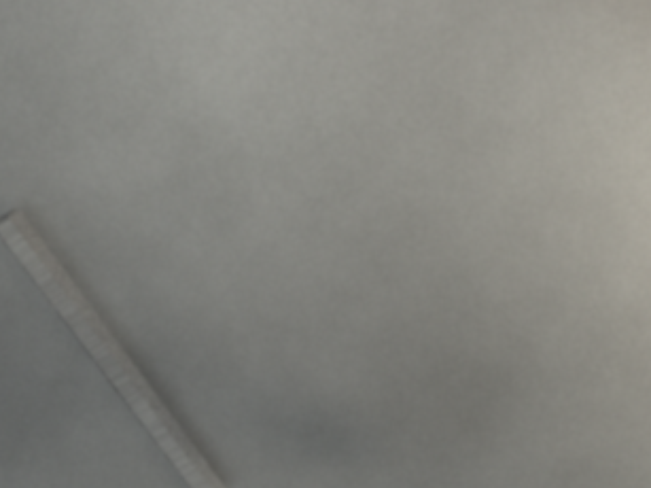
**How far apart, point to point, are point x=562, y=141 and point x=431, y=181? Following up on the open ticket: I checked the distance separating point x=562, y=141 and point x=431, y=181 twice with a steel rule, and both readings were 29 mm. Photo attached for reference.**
29 mm.

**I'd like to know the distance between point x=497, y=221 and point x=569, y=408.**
Approximately 52 mm.

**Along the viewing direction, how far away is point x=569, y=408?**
Approximately 223 mm.

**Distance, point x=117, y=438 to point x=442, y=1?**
Approximately 121 mm.

